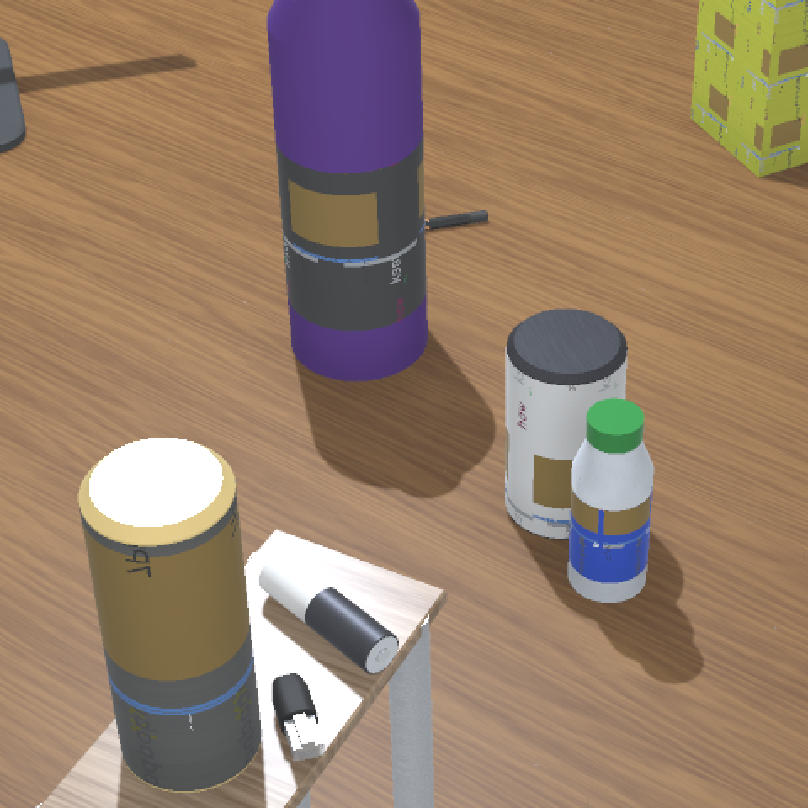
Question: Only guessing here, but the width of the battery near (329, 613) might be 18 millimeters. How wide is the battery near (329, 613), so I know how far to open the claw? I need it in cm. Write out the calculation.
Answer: Depth ≈ 80.5 cm
Edge pixels: (314, 630), (342, 595)
Size in the image = √((342 − 314)² + (630 − 595)²) = 45 px
Focal length ≈ 2040 px
Physical size = depth × size in the image ÷ focal length = 80.5 × 45 ÷ 2040 = 1.8 cm
